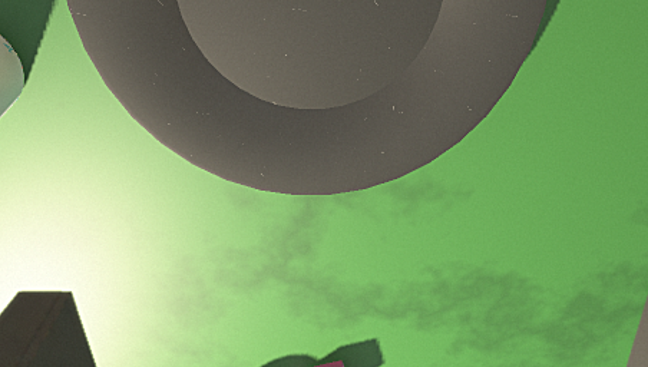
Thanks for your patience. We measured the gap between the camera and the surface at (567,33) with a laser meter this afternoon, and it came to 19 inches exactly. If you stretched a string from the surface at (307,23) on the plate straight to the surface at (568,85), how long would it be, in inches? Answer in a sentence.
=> Measured point to point, the surface at (307,23) on the plate and the surface at (568,85) are 8 inches apart.
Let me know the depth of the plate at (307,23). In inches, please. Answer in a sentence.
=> The distance from the camera to the plate at (307,23) is 18 inches.
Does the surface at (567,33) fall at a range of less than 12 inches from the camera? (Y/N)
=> N
